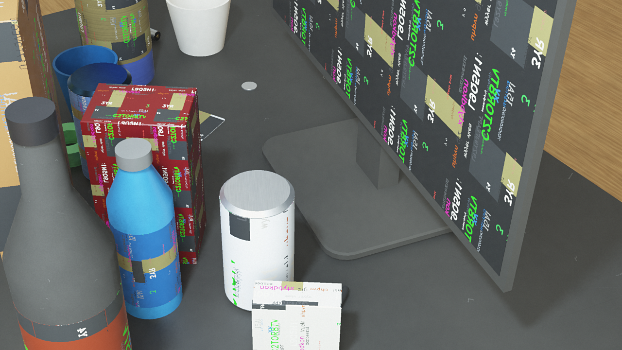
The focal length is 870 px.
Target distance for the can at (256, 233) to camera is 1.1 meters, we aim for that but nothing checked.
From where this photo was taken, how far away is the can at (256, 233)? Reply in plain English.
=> It's 0.748 meters away.
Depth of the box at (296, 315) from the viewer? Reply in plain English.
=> It's about 0.732 meters away.
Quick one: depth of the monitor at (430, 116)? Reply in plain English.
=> Somewhere near 0.771 meters.
